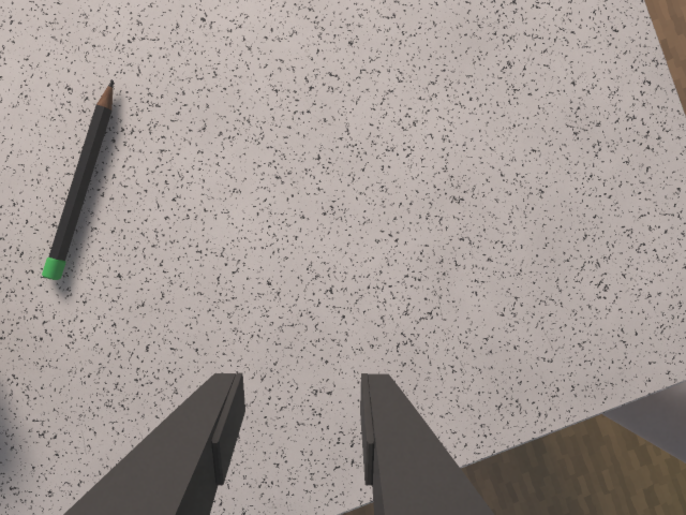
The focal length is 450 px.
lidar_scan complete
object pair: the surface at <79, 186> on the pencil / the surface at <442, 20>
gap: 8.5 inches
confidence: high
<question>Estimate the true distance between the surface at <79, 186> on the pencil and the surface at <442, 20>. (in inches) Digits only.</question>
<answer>8.5</answer>
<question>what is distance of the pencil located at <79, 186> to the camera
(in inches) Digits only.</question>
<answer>9.3</answer>
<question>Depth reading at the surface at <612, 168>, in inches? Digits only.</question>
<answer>10</answer>
